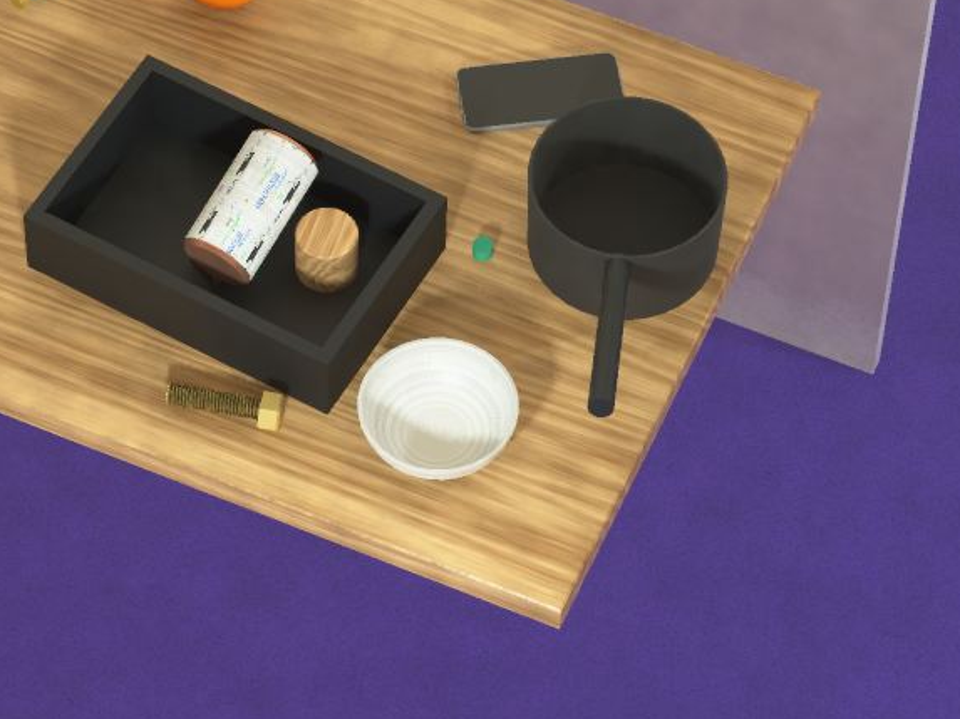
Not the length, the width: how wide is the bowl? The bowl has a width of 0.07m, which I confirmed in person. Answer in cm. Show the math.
True size = 7.0 cm (your figure)
So the width is 7.0 cm.
